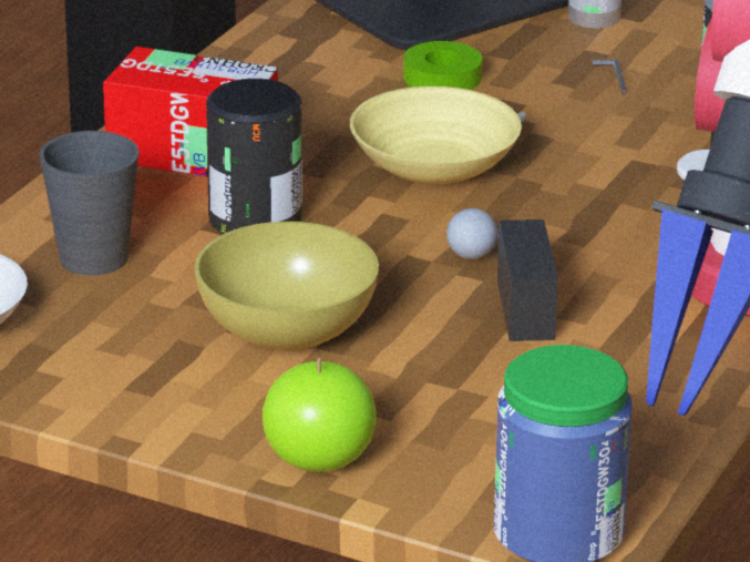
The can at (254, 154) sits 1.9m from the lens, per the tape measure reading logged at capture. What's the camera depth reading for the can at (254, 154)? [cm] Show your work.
Distance from the camera = 190.0 cm (as stated)
So the depth is 190.0 cm.
